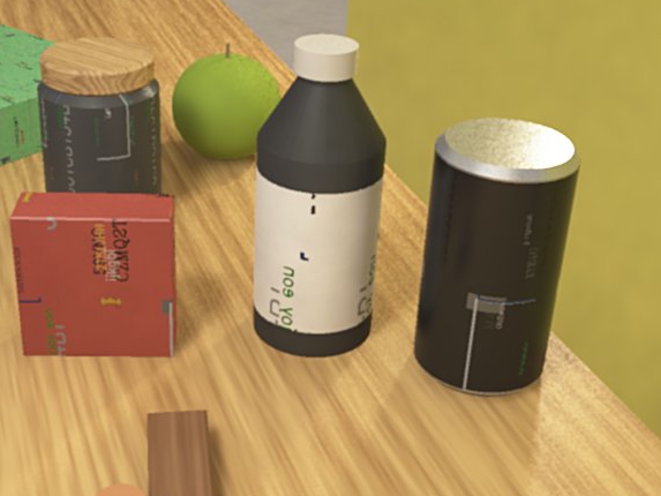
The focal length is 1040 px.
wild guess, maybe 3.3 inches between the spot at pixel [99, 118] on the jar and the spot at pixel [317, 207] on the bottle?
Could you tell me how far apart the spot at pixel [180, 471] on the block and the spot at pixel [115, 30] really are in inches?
25.8 inches.
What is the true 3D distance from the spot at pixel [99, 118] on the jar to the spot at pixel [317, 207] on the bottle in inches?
6.3 inches.
